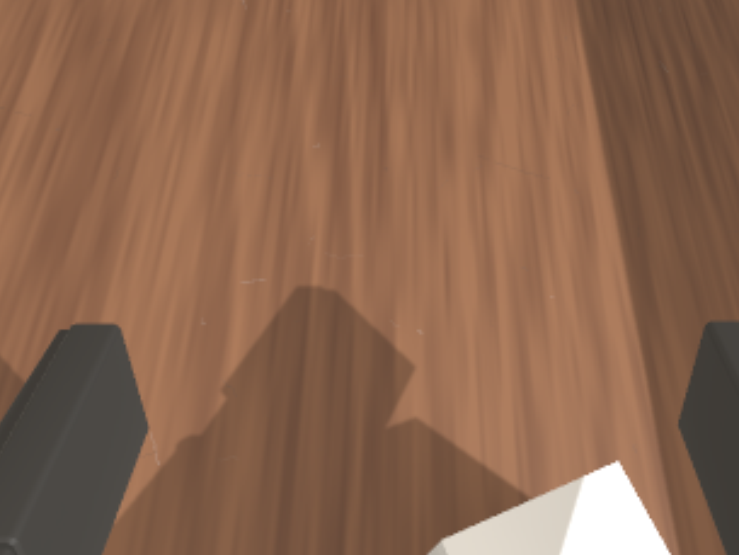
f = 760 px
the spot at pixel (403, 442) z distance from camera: 18.2 centimeters
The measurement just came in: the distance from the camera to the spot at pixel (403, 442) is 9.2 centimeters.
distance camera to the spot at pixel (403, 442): 9.2 centimeters
